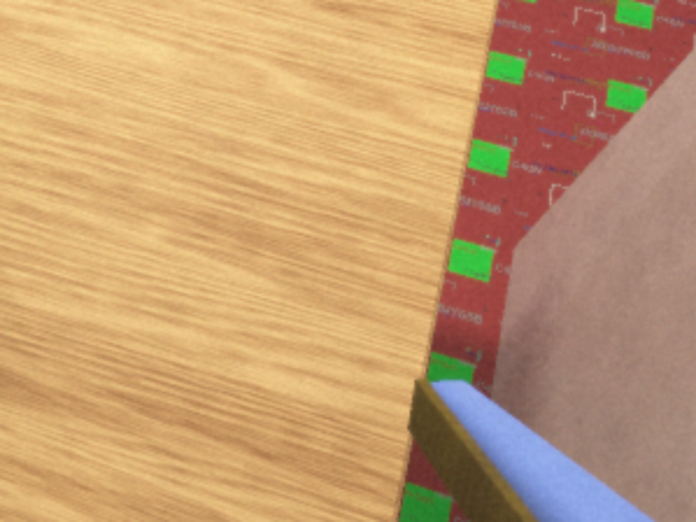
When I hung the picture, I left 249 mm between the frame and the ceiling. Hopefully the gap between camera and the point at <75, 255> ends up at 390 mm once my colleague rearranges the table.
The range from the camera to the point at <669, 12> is 1714 mm.
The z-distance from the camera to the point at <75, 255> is 292 mm.
